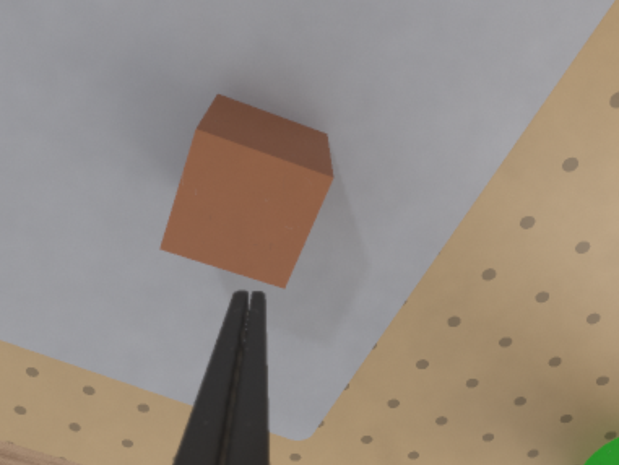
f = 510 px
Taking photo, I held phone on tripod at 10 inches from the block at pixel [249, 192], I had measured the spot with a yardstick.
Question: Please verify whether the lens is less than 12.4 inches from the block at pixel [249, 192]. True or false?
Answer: True

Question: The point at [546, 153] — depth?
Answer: The camera is 12.7 inches from the point at [546, 153].

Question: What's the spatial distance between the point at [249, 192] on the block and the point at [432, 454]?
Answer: I get 12.5 inches.

